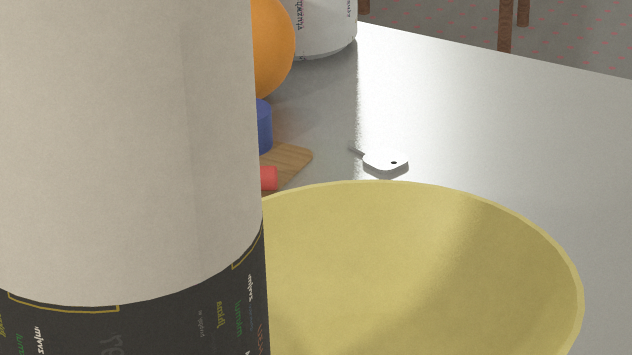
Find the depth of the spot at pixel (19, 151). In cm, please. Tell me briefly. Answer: Looks like 31 centimetres.
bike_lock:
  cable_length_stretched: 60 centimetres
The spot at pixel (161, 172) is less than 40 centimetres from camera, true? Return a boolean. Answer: True
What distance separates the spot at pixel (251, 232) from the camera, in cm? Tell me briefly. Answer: The spot at pixel (251, 232) sits about 36 centimetres away.
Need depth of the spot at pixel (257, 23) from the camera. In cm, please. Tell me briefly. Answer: 74 centimetres.
